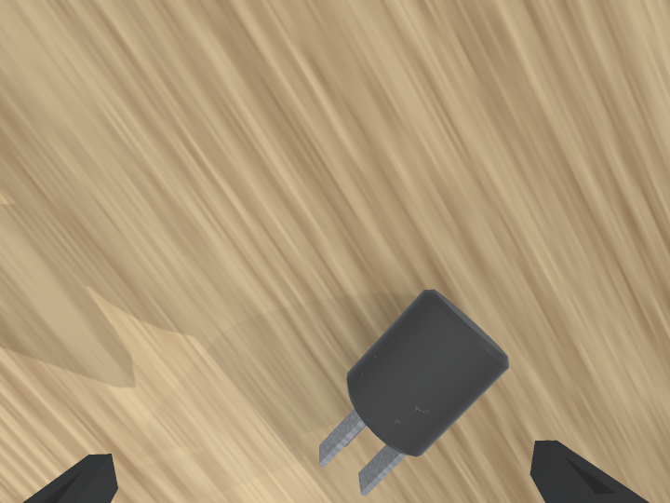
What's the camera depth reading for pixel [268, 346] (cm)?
11.2 cm
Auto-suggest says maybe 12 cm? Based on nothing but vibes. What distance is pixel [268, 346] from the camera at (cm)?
11.2 cm
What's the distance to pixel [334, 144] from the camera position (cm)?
10 cm
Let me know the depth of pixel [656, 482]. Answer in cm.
12.7 cm
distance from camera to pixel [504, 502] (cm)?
12.6 cm
